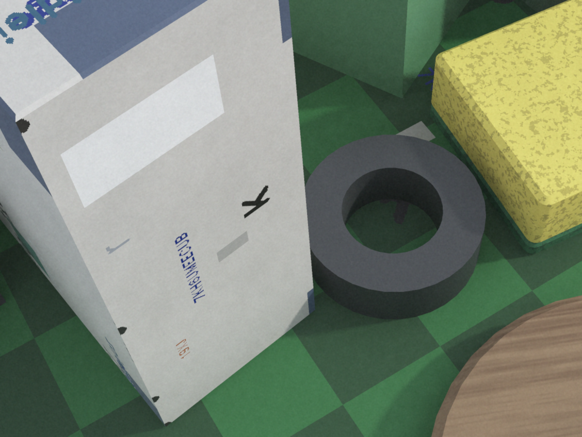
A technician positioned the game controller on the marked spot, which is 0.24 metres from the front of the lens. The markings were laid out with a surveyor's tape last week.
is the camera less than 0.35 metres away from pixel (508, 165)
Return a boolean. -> True
